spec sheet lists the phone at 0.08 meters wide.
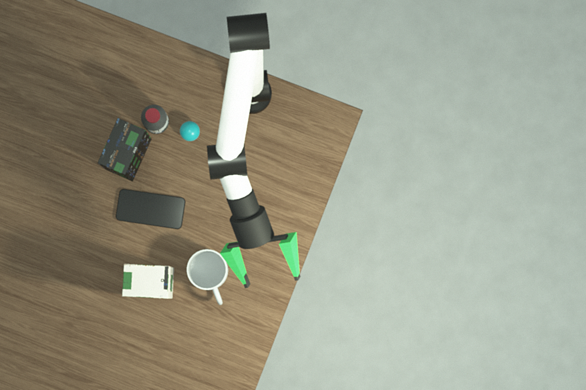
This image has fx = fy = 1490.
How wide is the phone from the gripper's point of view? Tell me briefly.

From what you told me, 0.08 meters.

